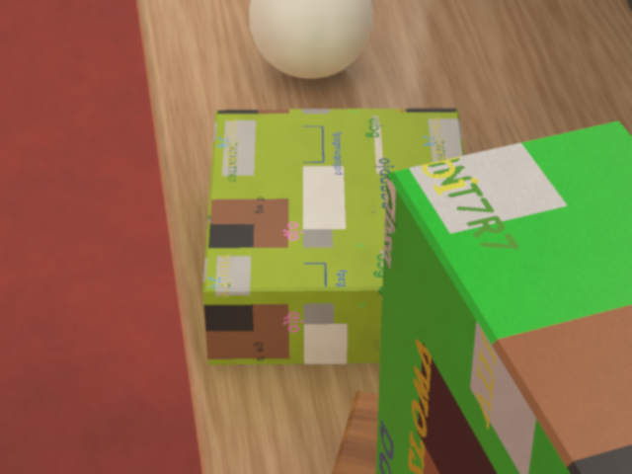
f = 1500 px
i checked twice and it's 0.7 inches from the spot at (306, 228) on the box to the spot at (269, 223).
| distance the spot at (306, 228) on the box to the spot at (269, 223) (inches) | 0.7 |
